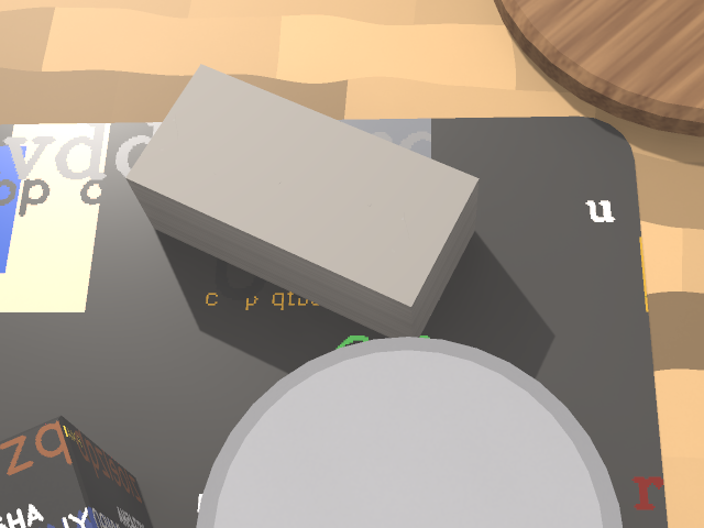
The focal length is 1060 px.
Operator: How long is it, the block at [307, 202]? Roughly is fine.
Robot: It measures roughly 9 centimetres.
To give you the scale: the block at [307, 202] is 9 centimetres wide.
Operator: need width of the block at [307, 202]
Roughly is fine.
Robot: 9 centimetres wide.
